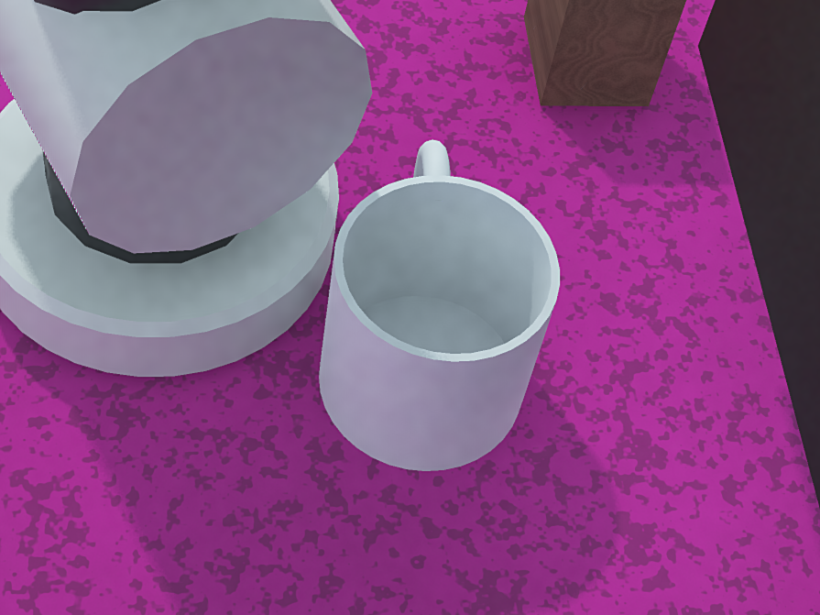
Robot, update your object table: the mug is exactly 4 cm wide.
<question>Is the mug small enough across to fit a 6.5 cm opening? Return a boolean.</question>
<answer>True</answer>
